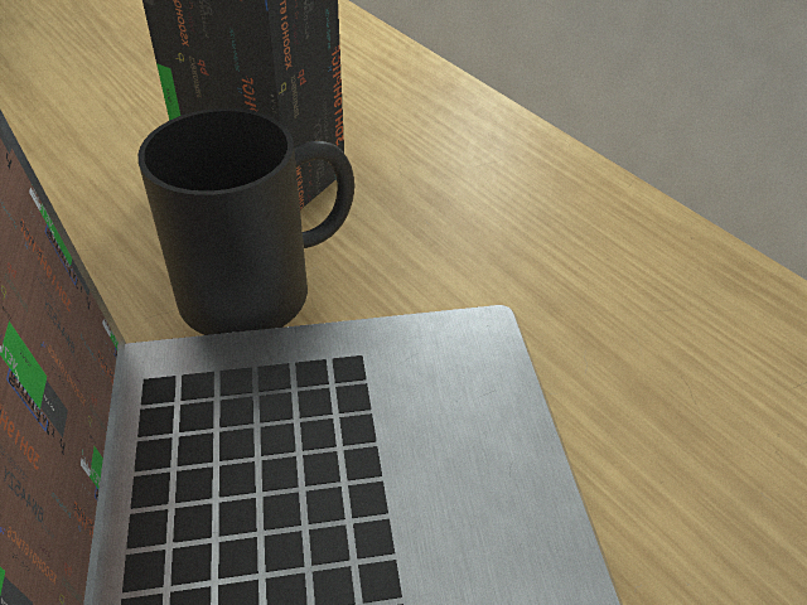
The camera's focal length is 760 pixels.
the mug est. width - 11.1 cm.
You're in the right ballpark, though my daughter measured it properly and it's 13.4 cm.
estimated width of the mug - 13.4 cm.
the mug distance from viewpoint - 44.3 cm.
